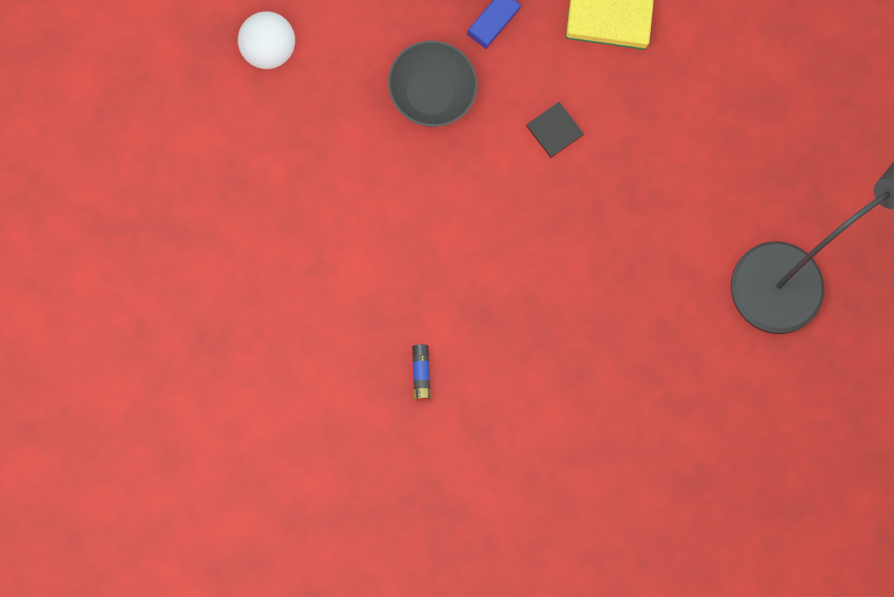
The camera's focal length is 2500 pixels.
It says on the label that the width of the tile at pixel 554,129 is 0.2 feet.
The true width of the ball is 0.3 feet.
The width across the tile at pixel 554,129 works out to 0.2 feet.
